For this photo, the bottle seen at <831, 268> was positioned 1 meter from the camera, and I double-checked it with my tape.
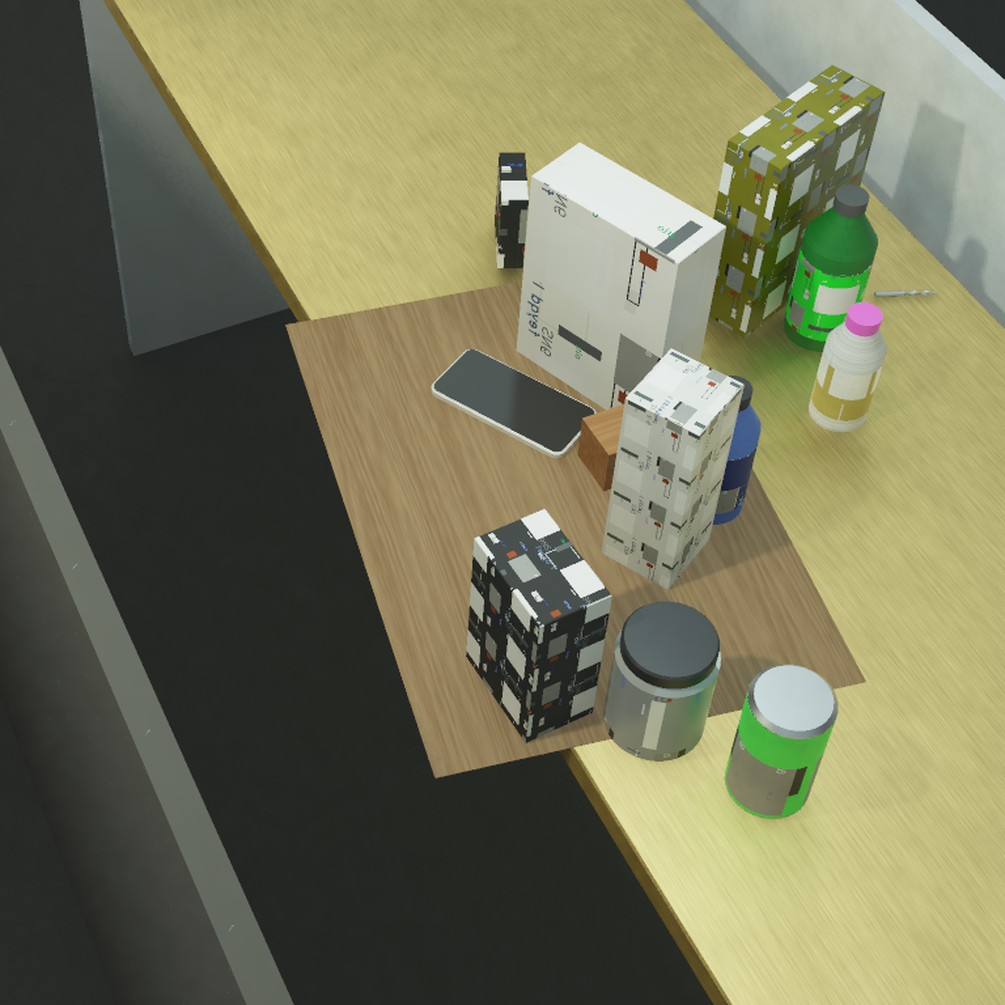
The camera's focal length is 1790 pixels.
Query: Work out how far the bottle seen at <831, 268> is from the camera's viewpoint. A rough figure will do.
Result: 1 meter
